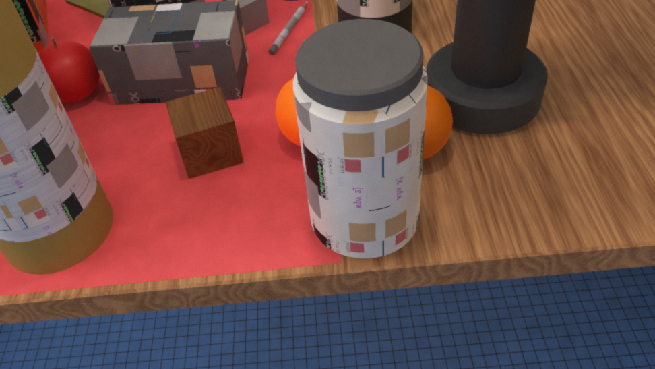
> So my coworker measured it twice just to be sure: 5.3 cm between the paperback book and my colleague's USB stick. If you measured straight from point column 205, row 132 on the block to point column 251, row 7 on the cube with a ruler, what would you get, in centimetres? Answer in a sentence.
The distance from point column 205, row 132 on the block to point column 251, row 7 on the cube is 21.3cm.
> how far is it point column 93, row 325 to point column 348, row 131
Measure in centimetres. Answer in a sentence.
The segment joining point column 93, row 325 and point column 348, row 131 has a length of 98.2cm.
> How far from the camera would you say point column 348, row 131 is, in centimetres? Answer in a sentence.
Seen from the camera, point column 348, row 131 lies at a depth of 35.3cm.
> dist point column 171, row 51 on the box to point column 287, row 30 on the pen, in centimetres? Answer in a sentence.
Measured point to point, point column 171, row 51 on the box and point column 287, row 30 on the pen are 14.8cm apart.
